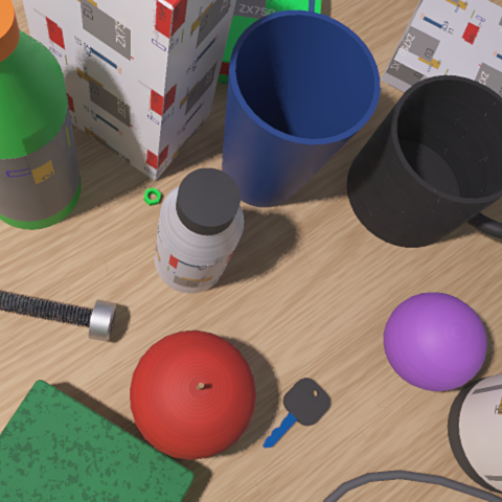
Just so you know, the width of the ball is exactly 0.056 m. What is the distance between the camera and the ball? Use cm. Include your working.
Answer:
Real span ≈ 5.6 cm, as given
Endpoints: (398, 305), (471, 378)
Span in pixels = √((471 - 398)² + (378 - 305)²) = 103 px
Focal length ≈ 640 px
Depth = focal length × real span / span in pixels = 640 × 5.6 / 103 = 34.8 cm
